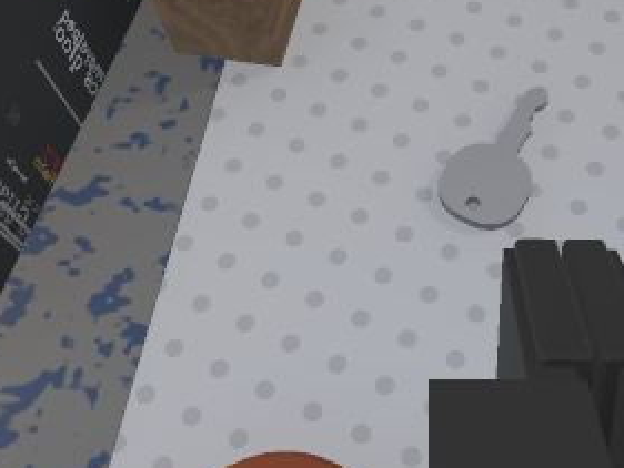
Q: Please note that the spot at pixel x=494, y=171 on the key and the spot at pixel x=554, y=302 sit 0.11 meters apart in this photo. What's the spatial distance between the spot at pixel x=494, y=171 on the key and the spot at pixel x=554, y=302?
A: 0.11 meters
